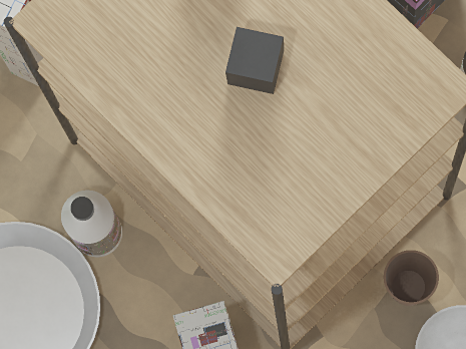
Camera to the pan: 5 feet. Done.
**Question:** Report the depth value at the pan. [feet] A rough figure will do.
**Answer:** Based on your figure, 5 feet.

